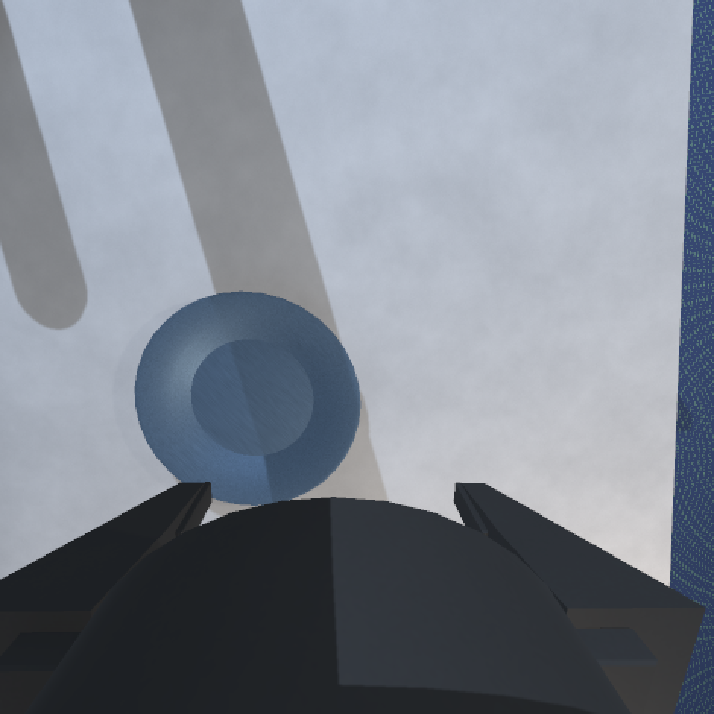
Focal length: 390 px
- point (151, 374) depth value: 31.8 cm
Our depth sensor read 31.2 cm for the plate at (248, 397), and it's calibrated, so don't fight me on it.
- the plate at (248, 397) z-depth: 31.2 cm
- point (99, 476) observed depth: 32.5 cm
